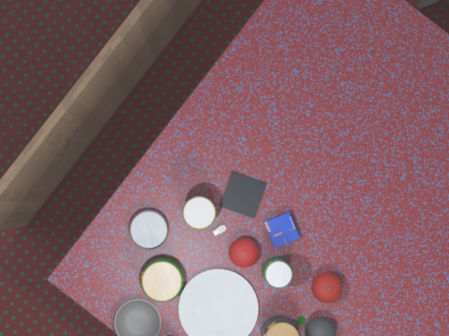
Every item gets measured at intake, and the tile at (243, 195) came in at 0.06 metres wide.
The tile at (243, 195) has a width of 0.06 metres.
